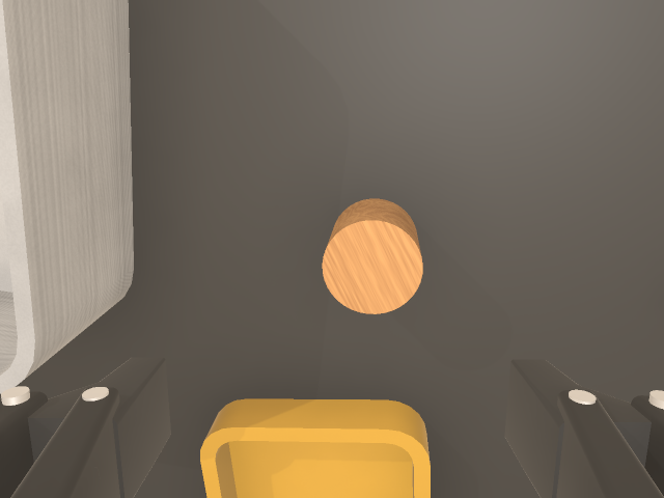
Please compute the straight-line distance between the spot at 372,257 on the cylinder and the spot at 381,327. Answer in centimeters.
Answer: Around 6.1 centimetres
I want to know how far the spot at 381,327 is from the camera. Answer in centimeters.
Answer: Around 24.4 centimetres
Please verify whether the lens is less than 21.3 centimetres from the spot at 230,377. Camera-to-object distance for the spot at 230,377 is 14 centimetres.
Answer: Yes
